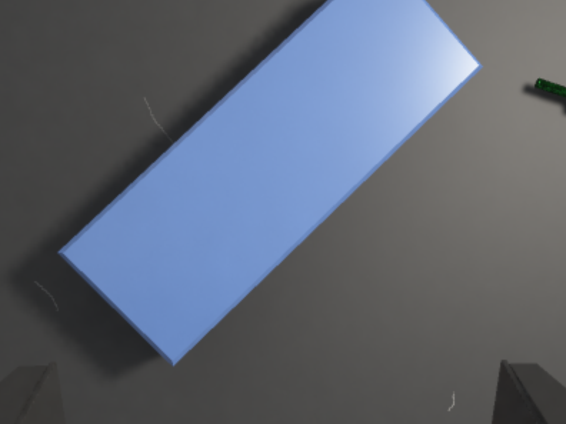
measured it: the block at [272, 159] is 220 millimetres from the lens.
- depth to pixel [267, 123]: 220 millimetres.
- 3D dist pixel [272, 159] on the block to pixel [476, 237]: 95 millimetres.
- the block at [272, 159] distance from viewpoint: 220 millimetres.
